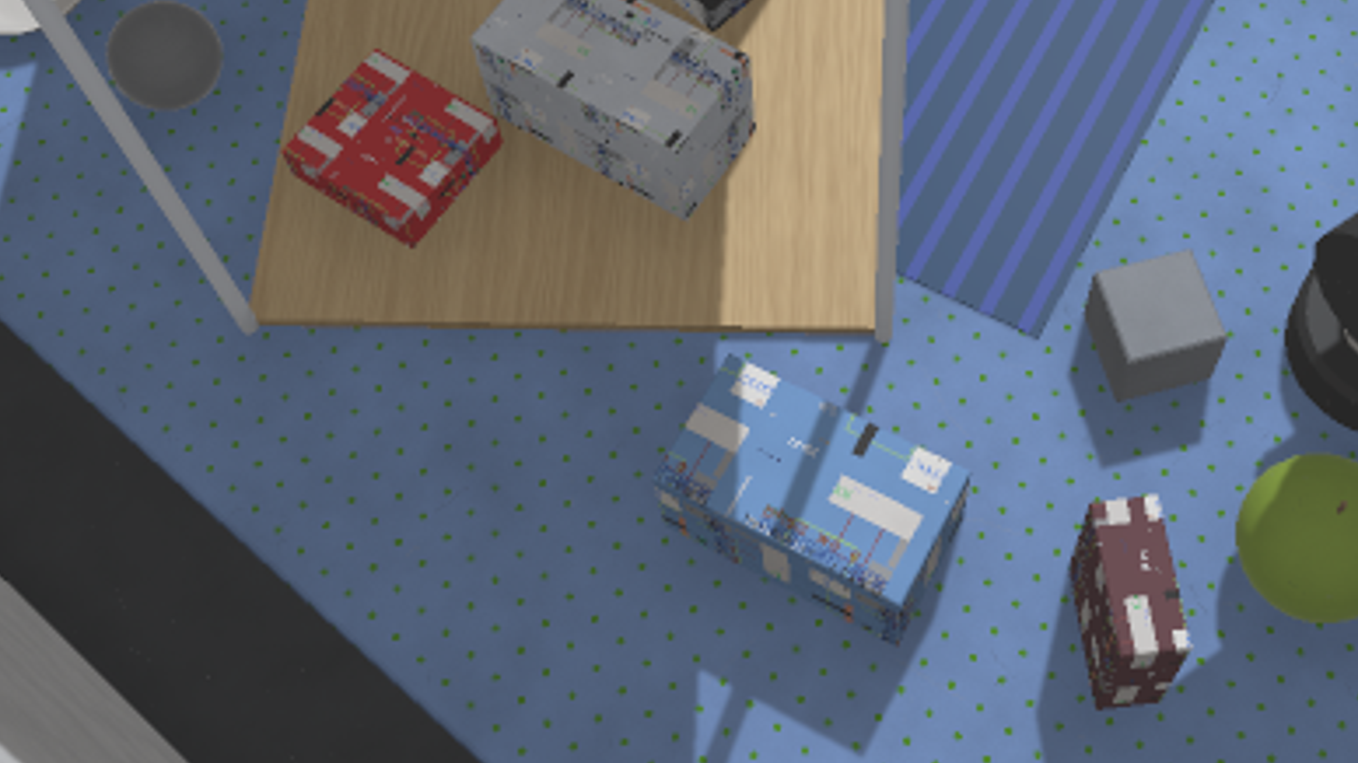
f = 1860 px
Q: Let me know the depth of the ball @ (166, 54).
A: Around 95.6 cm.
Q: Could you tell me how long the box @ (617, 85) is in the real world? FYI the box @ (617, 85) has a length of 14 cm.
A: It's 14 cm long.
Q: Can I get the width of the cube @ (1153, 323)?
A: 6 cm
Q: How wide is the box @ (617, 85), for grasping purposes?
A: 9.1 cm
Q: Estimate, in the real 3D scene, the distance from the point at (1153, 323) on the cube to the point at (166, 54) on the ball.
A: 51.5 cm
